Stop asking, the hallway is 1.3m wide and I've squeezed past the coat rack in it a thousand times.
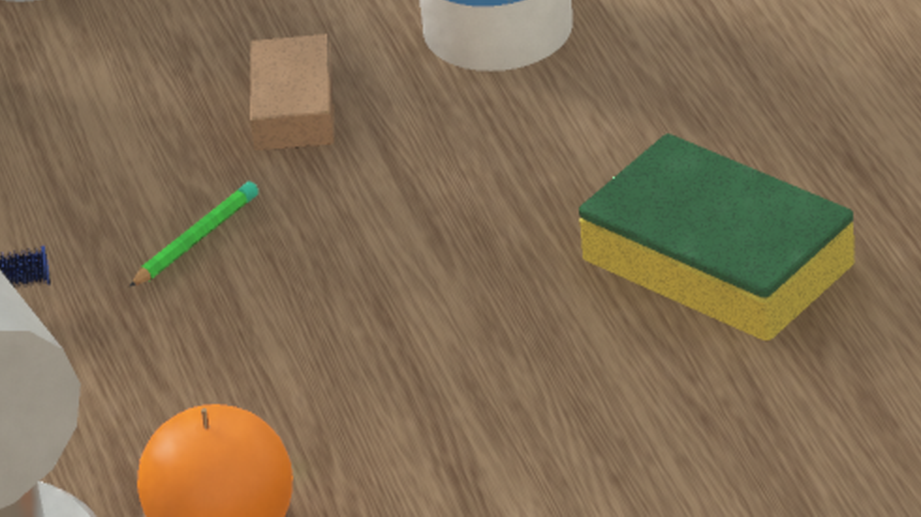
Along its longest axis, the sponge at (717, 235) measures 0.11m.
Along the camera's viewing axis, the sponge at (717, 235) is 1.87m out.
